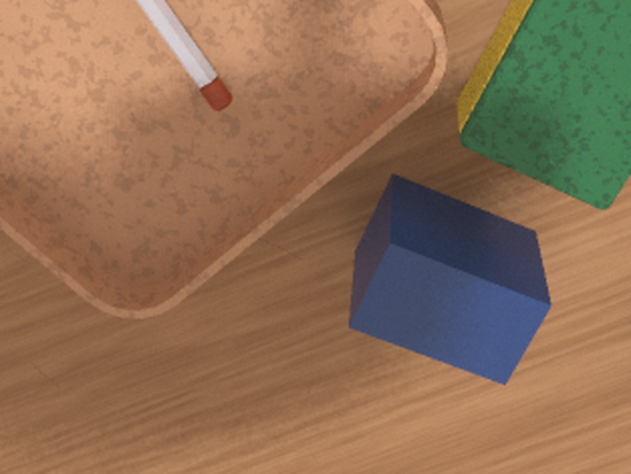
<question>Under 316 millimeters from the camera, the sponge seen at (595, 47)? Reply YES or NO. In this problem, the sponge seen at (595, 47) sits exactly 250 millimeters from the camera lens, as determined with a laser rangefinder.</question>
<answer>YES</answer>
